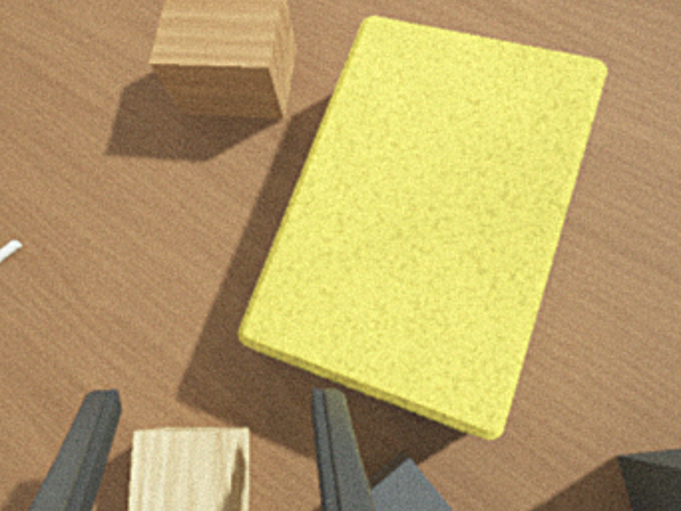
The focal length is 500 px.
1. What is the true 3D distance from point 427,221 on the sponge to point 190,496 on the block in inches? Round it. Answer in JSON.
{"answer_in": 4}
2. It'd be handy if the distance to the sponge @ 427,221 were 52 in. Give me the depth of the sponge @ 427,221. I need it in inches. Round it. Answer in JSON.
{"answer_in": 5}
